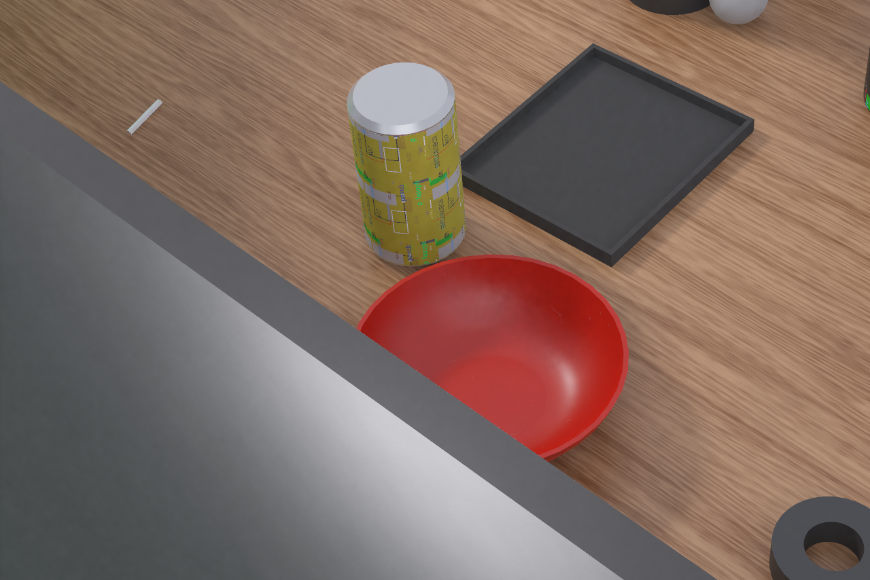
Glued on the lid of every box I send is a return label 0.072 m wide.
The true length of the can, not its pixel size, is 0.132 m.
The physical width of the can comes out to 0.065 m.
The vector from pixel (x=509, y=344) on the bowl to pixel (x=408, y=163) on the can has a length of 0.127 m.
